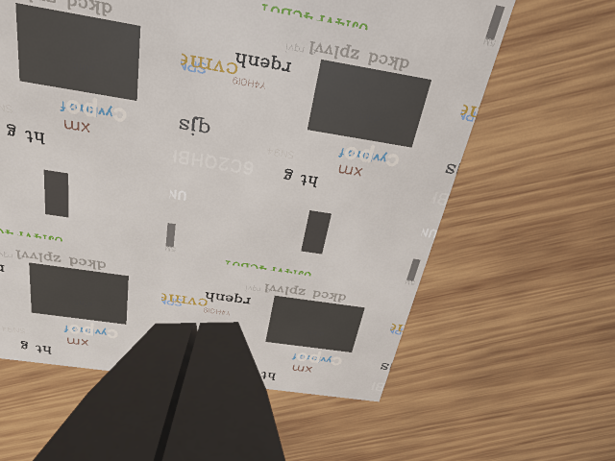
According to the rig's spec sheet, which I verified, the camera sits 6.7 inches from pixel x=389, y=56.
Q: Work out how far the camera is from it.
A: 6.7 inches
